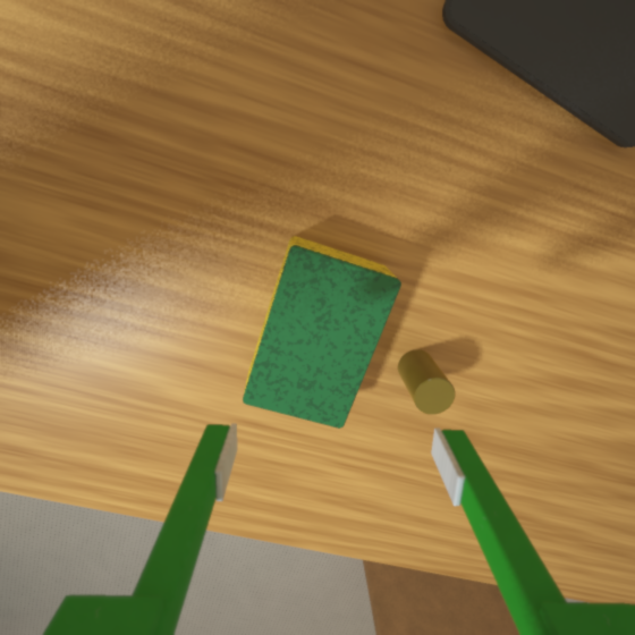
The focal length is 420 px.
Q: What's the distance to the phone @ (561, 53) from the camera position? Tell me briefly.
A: About 22.8 centimetres.
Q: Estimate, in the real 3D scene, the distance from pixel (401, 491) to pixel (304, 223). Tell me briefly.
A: approx 22 centimetres
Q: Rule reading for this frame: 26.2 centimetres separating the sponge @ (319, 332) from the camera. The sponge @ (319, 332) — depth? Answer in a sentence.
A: The stated value is 26.2 centimetres.
